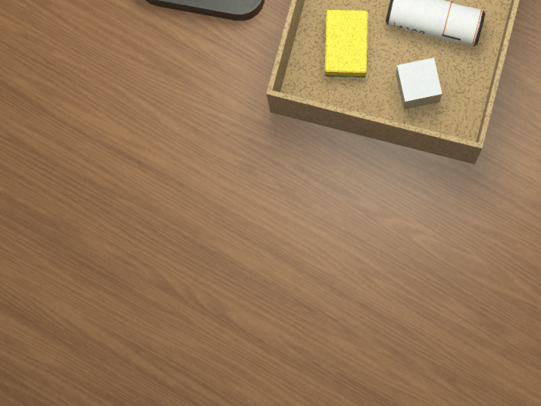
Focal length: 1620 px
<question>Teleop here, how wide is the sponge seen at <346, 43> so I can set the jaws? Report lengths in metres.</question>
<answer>Something like 0.06 metres.</answer>
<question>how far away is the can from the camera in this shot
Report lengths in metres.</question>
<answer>2.26 metres or so.</answer>
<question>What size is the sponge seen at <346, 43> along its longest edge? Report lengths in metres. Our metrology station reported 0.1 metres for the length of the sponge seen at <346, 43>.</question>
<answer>0.1 metres, going by the figure you gave.</answer>
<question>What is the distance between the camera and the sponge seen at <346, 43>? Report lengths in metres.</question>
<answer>The depth is 2.4 metres.</answer>
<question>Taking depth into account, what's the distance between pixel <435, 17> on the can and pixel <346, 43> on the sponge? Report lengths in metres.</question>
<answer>It comes to 0.14 metres.</answer>
